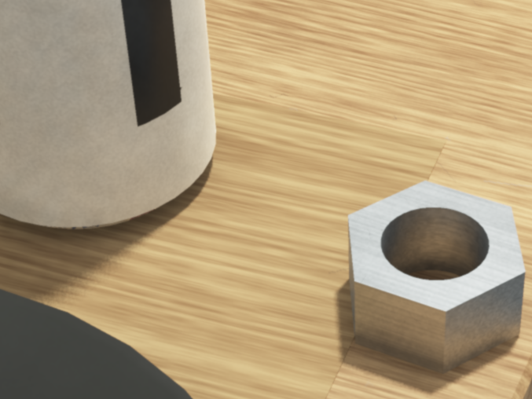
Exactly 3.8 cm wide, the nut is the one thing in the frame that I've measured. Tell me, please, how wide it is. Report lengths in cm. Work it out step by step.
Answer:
Real size ≈ 3.8 cm (given)
Answer: 3.8 cm
